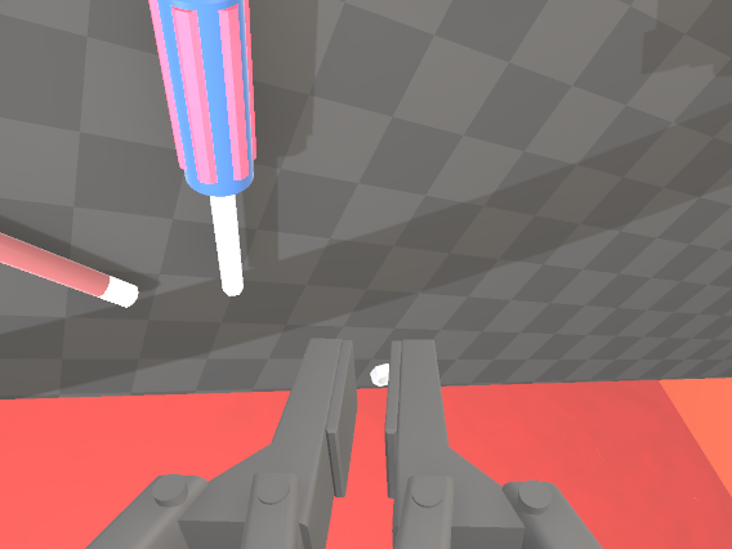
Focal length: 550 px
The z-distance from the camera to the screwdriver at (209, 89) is 6.9 inches.
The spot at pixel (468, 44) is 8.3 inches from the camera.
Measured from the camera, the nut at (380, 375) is 15.2 inches away.
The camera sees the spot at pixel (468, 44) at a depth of 8.3 inches.
